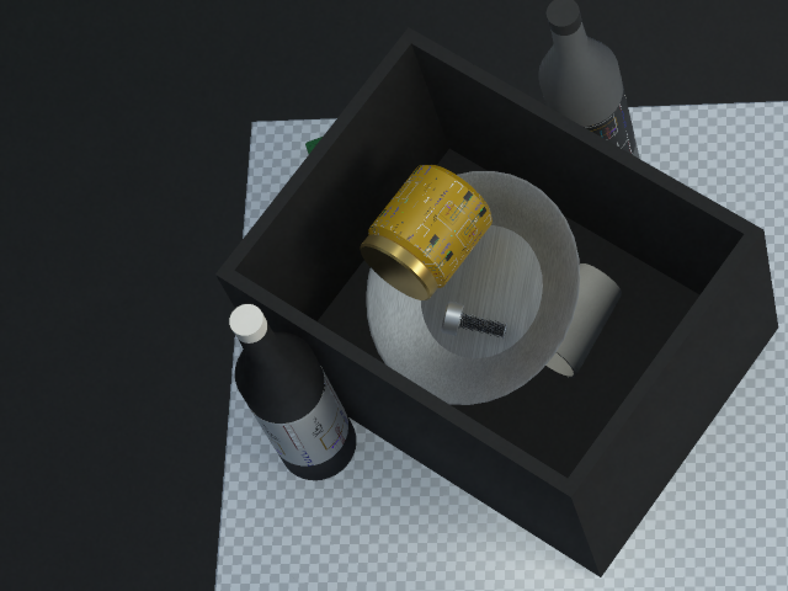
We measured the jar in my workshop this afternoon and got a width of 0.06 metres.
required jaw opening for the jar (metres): 0.06
